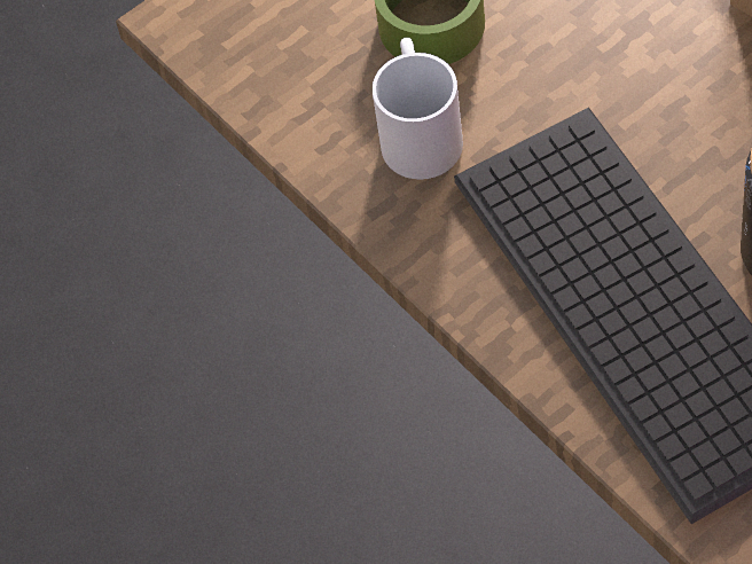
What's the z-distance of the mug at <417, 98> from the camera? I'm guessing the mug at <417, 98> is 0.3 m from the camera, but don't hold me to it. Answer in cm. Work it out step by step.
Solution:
True size ≈ 11.4 cm
Opposite edges: (409, 40), (424, 178)
Size in the image = sqrt((424 - 409)^2 + (178 - 40)^2) = 139 px
Focal length ≈ 2350 px
Distance from the camera = focal length * true size / size in the image = 2350 * 11.4 / 139 = 192.7 cm
